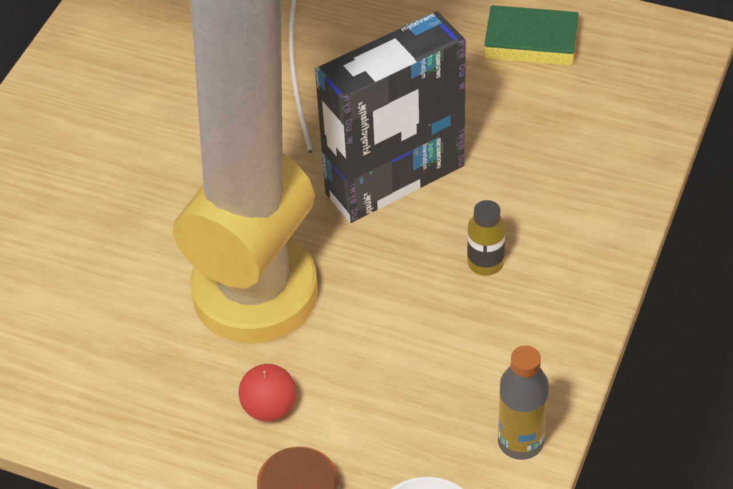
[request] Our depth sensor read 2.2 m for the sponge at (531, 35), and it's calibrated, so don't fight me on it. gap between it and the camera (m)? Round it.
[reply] 2.2 m
